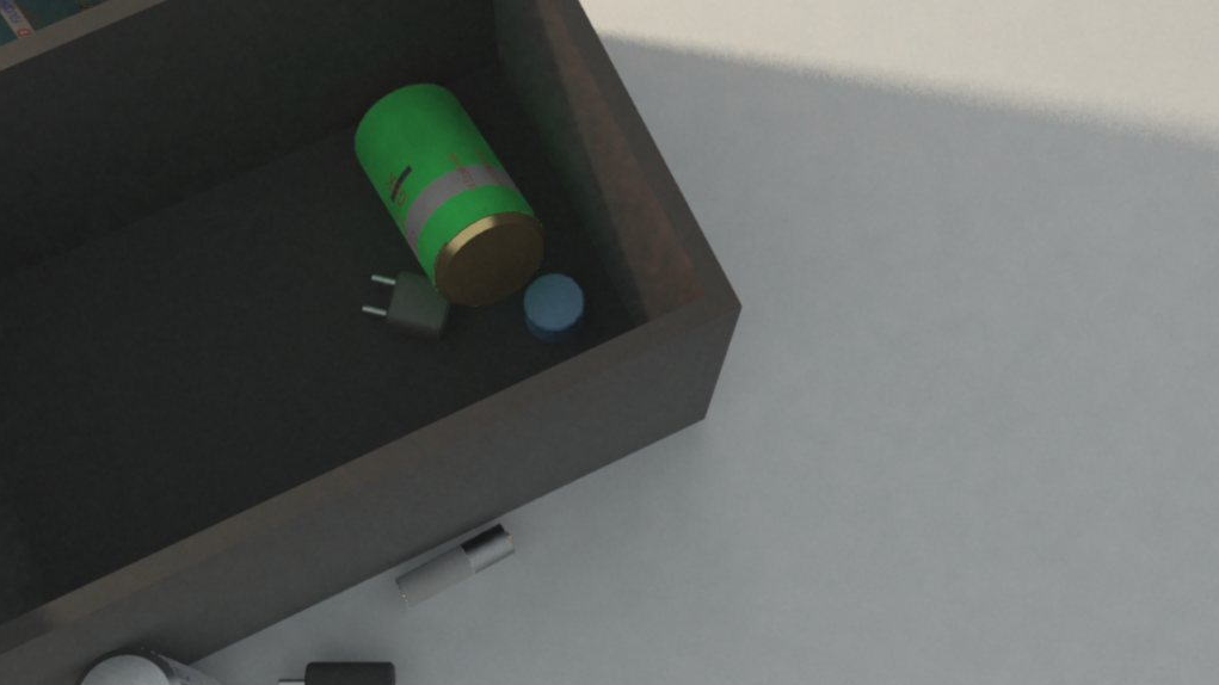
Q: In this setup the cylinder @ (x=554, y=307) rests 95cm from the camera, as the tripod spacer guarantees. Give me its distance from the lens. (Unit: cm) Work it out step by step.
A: Distance from the camera = 95.0 cm (from the question)
No estimate is needed, so the answer is 95.0 cm.
